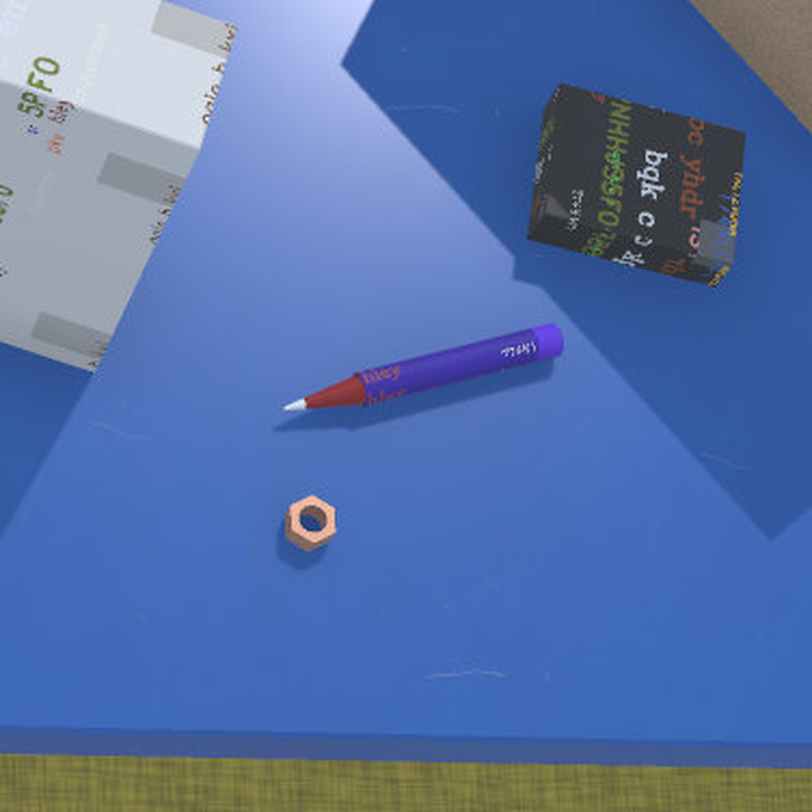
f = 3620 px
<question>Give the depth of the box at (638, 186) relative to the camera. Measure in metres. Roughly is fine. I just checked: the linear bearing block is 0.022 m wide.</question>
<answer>1.7 m</answer>
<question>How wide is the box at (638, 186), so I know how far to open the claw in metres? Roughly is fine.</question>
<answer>0.1 m</answer>
